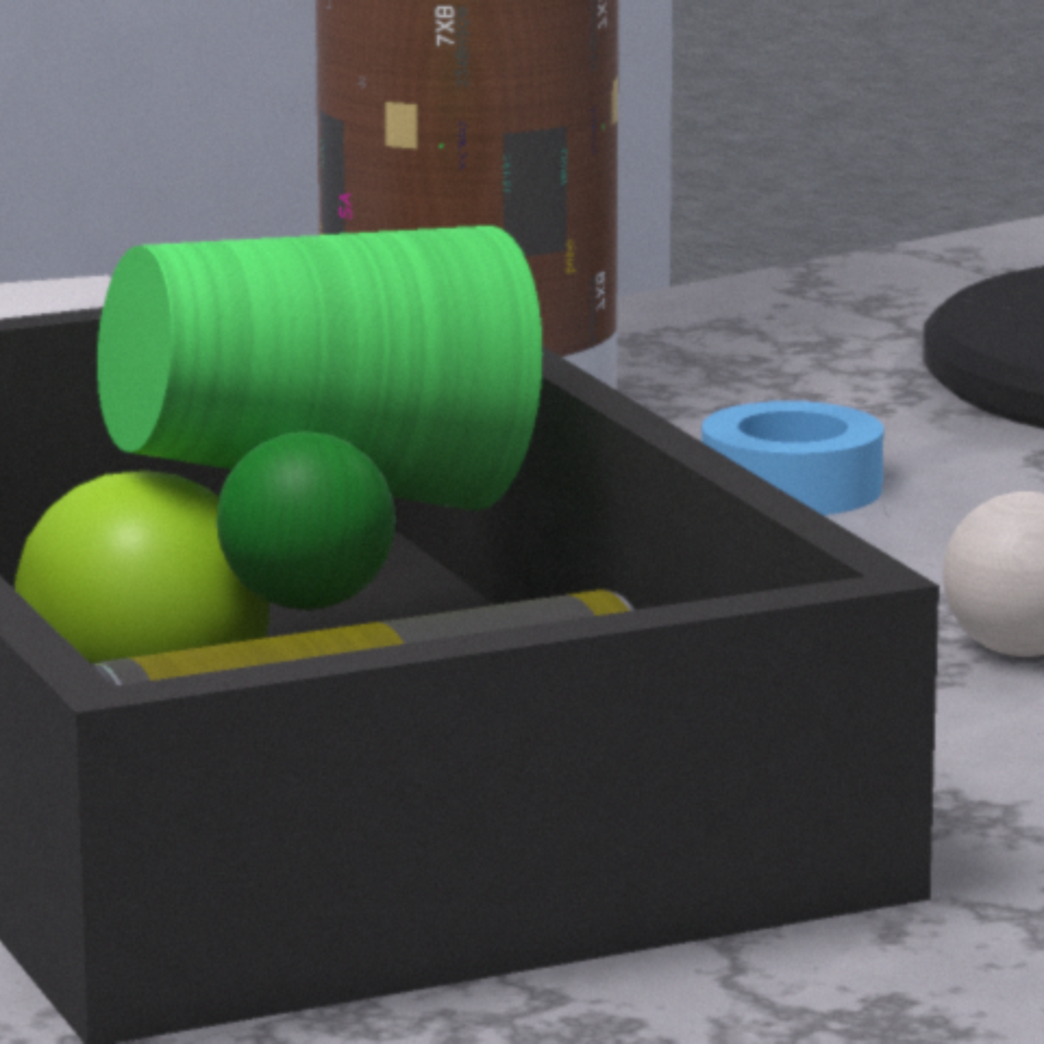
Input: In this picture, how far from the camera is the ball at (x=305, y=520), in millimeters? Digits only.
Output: 1042
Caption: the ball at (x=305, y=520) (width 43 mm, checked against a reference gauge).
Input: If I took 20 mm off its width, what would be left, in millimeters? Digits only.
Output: 23
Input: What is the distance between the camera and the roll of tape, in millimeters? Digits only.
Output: 1303
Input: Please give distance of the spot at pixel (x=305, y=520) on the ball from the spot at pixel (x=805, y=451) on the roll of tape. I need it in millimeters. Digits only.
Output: 272
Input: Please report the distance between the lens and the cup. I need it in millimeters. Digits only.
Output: 1097
